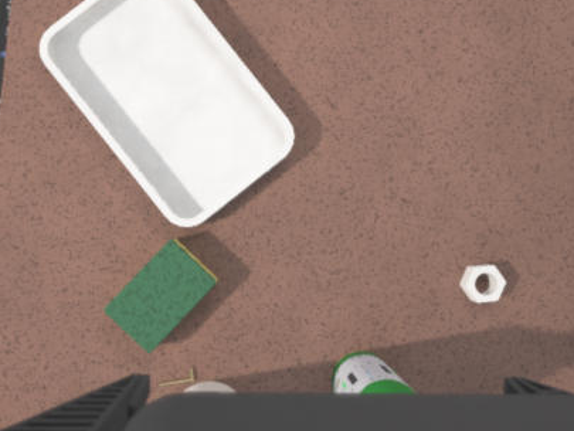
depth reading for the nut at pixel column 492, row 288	57cm.
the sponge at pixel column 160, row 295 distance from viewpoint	53cm.
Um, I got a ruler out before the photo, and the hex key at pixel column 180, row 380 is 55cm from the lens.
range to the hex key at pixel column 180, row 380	55cm.
